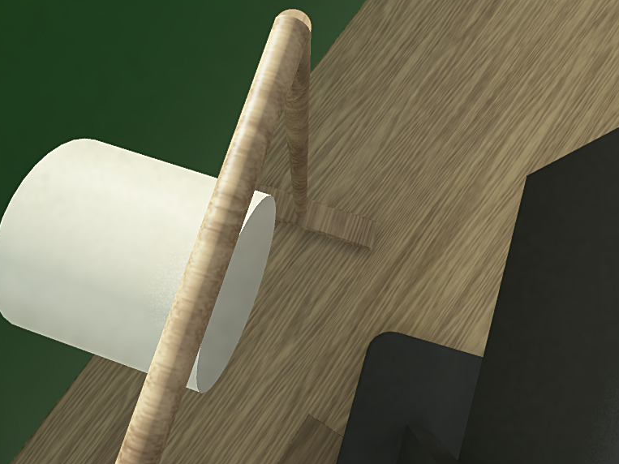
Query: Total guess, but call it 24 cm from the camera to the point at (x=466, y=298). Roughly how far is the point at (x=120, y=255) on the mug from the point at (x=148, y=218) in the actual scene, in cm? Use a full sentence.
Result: From the point at (x=120, y=255) on the mug to the point at (x=148, y=218) it is 1.7 centimetres.
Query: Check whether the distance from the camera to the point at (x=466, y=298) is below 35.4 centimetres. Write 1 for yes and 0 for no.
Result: 0
